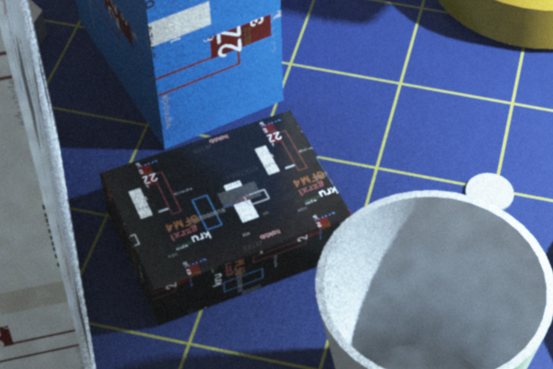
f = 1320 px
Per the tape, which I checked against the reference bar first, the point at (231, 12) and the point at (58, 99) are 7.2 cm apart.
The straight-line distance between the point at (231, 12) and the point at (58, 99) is 7.2 cm.
